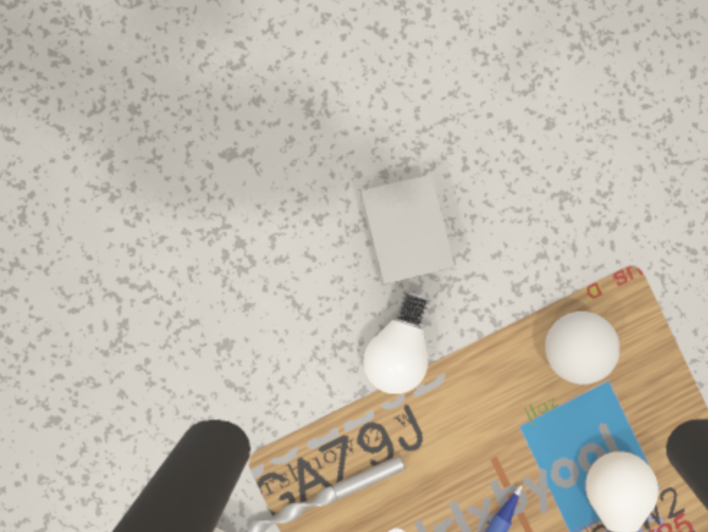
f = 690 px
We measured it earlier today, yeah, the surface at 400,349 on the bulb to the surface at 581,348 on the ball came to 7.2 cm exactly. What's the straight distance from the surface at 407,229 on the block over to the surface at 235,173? Approx. 7.8 cm
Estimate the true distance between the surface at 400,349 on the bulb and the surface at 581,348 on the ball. 7.2 cm
